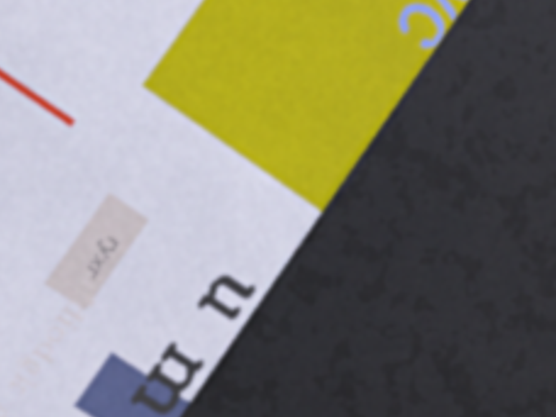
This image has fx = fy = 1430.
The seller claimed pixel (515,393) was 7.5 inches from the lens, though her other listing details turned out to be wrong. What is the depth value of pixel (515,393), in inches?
7.6 inches
